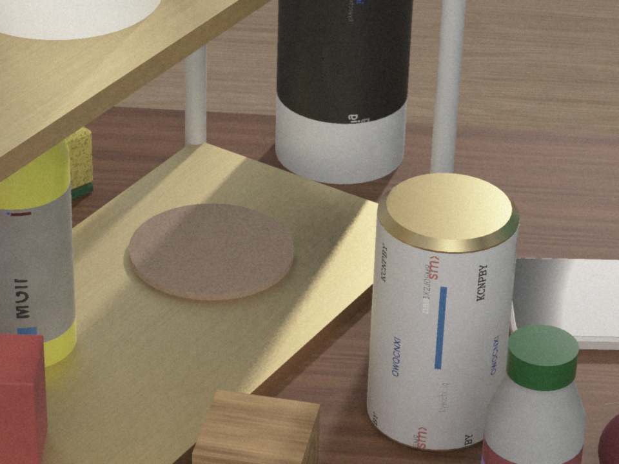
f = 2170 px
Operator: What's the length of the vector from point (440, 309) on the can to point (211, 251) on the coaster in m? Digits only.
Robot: 0.202
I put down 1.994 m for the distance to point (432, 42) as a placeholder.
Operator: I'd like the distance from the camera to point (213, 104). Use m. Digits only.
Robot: 2.816
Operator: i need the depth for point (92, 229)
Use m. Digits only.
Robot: 1.179
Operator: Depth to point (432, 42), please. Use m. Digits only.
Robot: 2.978
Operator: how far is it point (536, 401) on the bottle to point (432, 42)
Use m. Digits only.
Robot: 2.095
